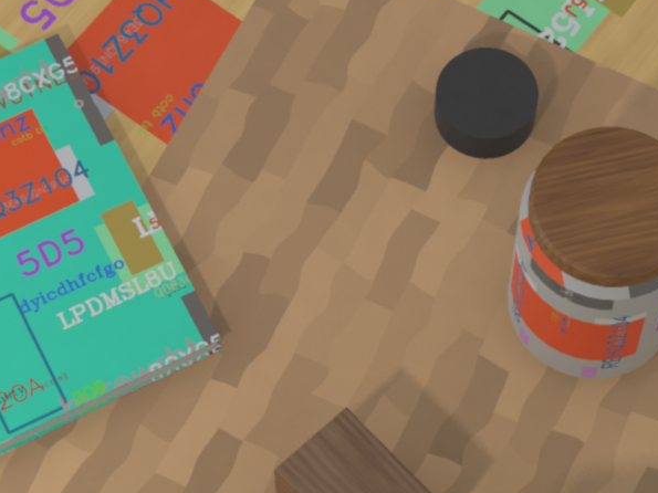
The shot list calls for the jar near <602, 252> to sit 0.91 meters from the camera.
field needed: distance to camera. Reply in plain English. Roughly 1.24 meters.
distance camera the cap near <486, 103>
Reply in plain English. Somewhere near 1.39 meters.
